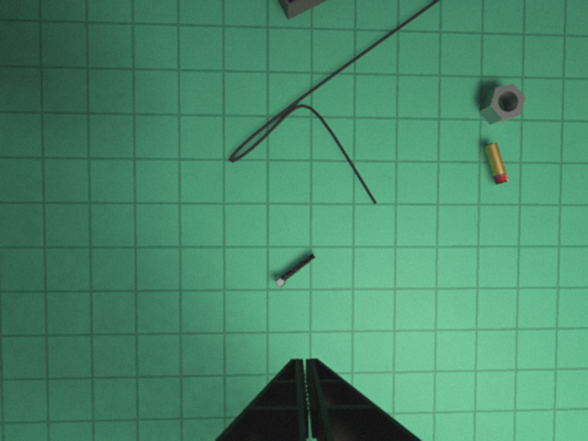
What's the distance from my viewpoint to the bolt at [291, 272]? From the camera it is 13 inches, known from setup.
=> 13 inches.
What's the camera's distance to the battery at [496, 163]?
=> 13.1 inches.
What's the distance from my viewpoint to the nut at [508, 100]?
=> 13.2 inches.
